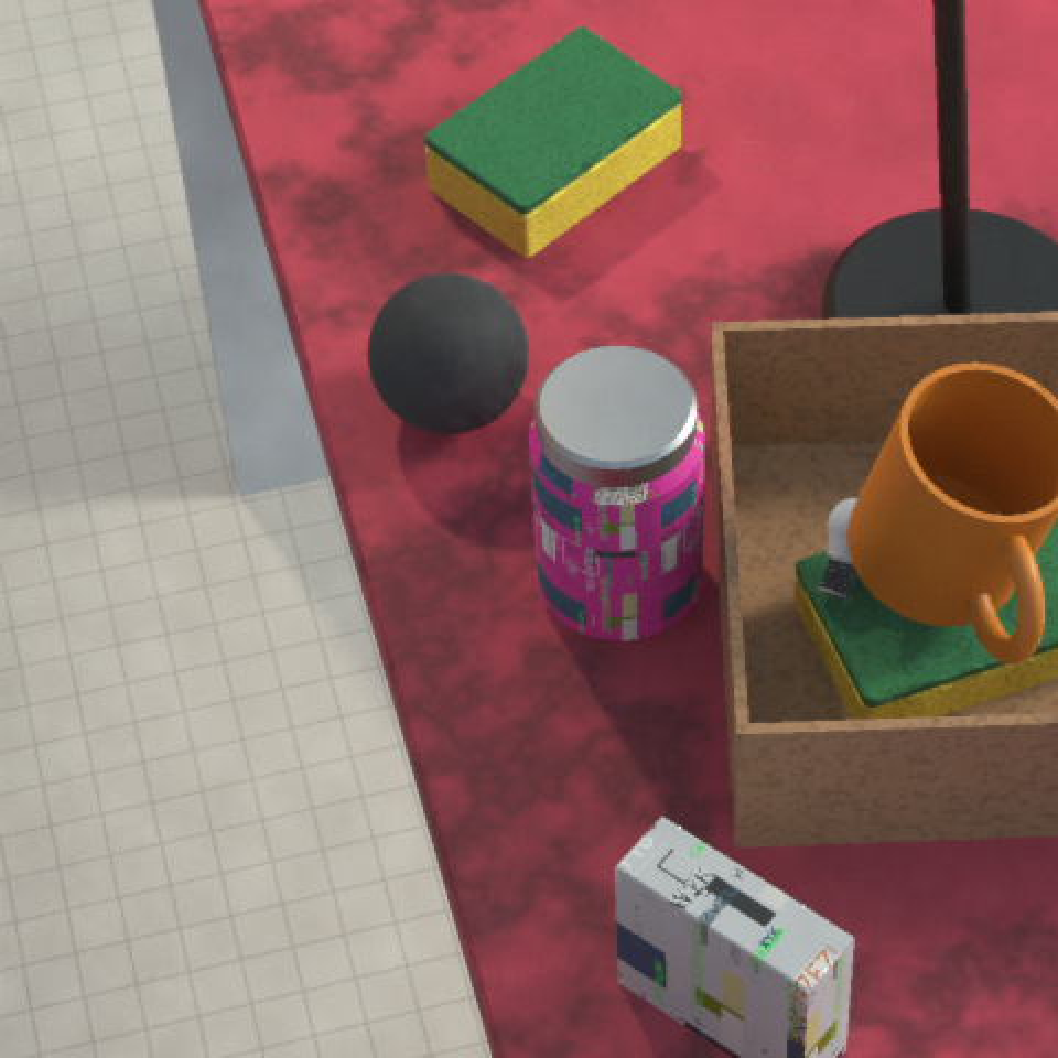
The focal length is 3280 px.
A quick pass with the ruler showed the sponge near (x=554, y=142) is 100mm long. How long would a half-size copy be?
It works out to 50mm.
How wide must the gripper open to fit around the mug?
The physical width of the mug comes out to 64mm.
